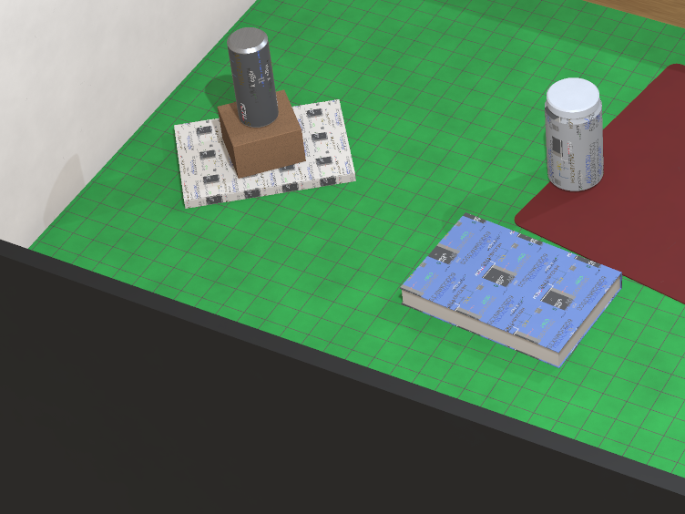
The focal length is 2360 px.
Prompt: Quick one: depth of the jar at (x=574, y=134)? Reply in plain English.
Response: Looks like 10 feet.

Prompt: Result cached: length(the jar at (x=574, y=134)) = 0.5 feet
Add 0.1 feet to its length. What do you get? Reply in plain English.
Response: It works out to 0.6 feet.

